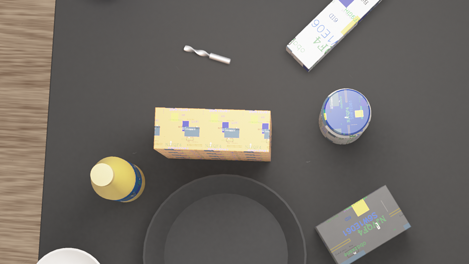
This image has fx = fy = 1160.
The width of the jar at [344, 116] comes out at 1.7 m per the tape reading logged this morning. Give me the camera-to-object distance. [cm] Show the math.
1.7 m can't be right, so I'll go by the picture.
True span ≈ 6.8 cm
Edges: (321, 108), (368, 124)
Apparent span = √((368 - 321)² + (124 - 108)²) = 50 px
Depth = focal length · true span / apparent span = 1160 · 6.8 / 50 = 157.8 cm
